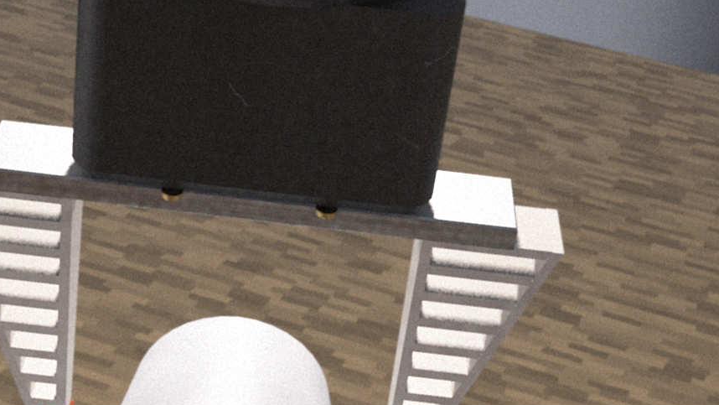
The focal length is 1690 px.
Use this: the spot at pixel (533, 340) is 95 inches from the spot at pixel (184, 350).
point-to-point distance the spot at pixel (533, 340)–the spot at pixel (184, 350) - 95 inches
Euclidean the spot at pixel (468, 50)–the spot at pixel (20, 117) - 46.3 inches
